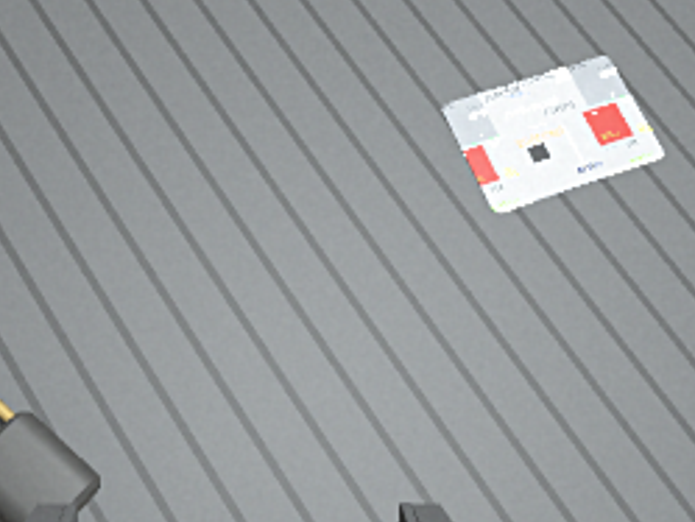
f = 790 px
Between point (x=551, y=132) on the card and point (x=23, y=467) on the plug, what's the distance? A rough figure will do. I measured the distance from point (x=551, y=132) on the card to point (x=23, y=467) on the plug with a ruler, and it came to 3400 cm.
It looks closer to 26 cm, so I'd double-check that 3400 cm.
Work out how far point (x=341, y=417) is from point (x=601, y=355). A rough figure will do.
11 cm.
